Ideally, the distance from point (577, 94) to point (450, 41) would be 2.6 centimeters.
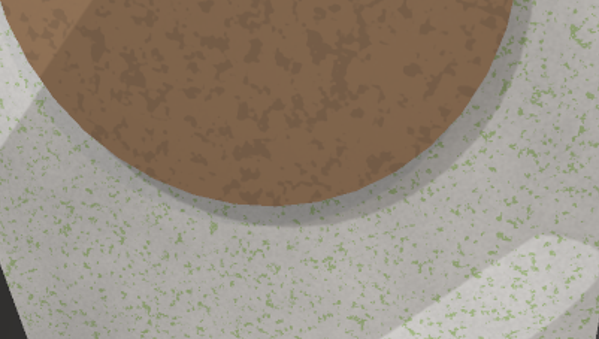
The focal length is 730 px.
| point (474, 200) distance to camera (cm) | 12.7 |
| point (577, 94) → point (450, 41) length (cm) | 2.3 |
